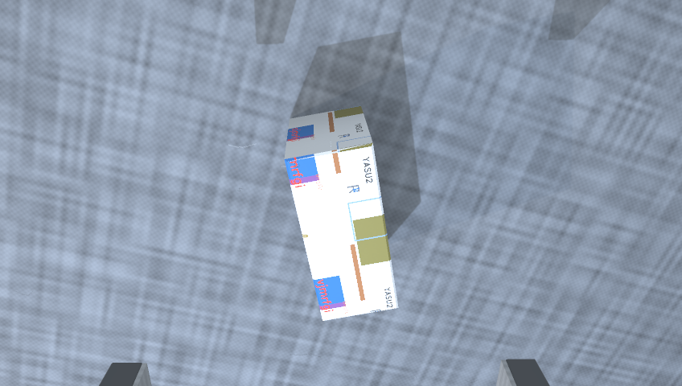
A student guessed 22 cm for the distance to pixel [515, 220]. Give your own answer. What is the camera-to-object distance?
The depth is 25.3 cm.
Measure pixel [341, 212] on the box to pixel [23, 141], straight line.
Approximately 14.5 cm.
